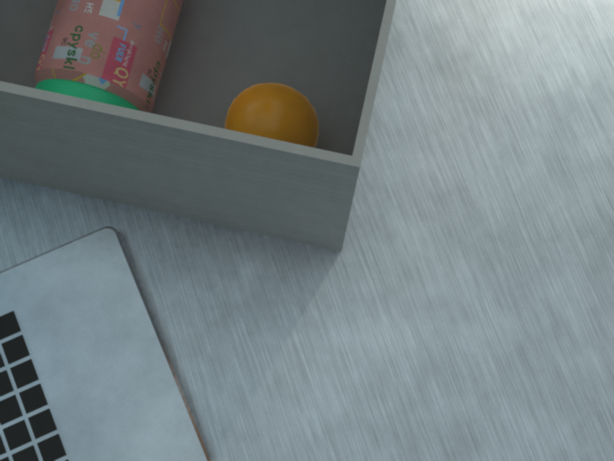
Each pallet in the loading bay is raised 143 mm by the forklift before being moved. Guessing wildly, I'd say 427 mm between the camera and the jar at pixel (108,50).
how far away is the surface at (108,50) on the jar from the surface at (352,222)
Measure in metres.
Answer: 0.215
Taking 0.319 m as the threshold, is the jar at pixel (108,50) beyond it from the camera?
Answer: Yes.
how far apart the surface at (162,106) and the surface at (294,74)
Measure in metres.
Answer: 0.107
